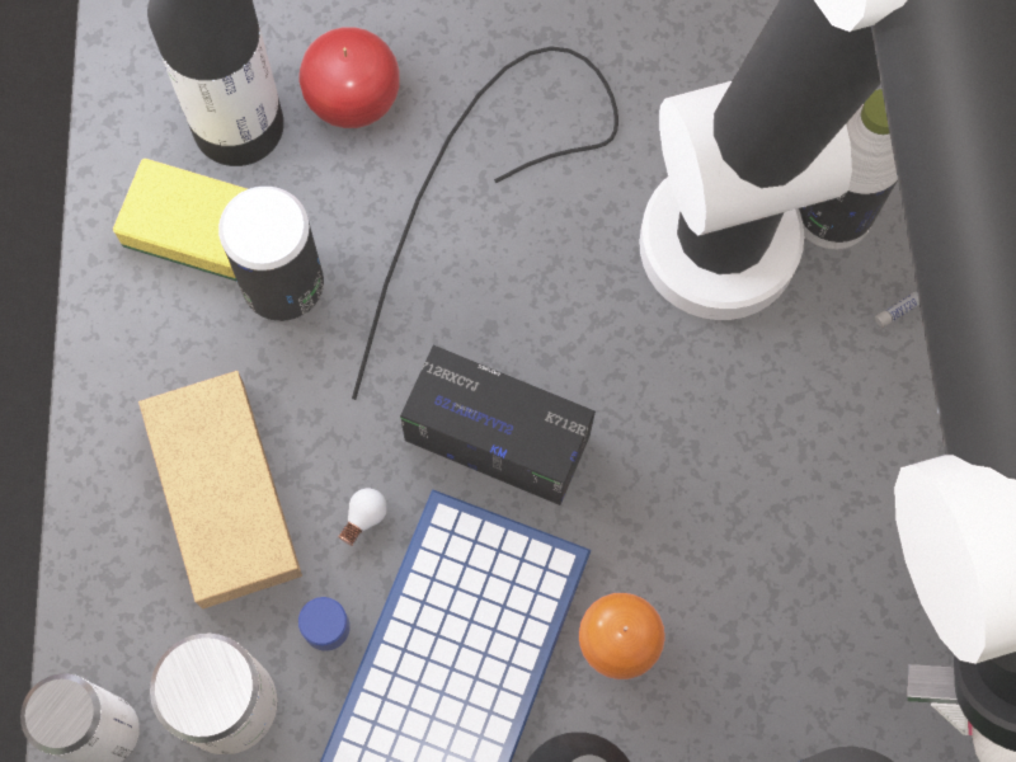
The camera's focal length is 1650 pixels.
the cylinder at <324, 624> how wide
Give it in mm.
~34 mm
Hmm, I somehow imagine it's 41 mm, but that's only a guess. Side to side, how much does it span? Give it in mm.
~34 mm
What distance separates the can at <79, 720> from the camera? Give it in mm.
~1086 mm
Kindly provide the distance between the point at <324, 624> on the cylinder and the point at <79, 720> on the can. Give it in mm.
~198 mm
